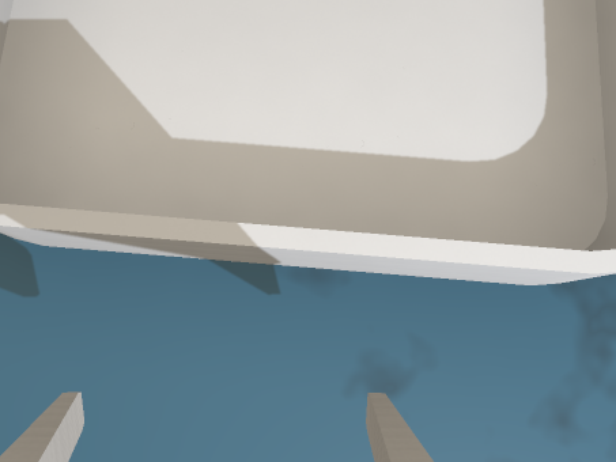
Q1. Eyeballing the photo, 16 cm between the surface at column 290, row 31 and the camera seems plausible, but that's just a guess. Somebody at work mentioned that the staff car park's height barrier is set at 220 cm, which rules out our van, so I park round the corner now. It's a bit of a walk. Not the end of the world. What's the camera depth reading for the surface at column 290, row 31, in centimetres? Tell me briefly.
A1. Estimated at 18 cm.

